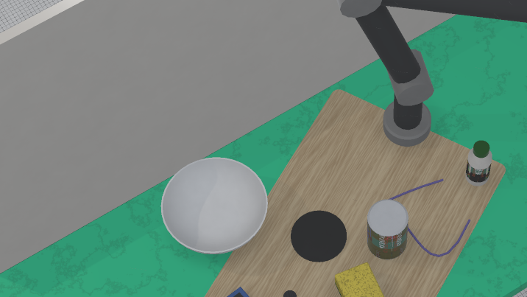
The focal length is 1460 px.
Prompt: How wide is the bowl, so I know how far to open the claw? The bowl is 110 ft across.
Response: Roughly 0.6 ft. The 110 ft figure must have the wrong number or unit.

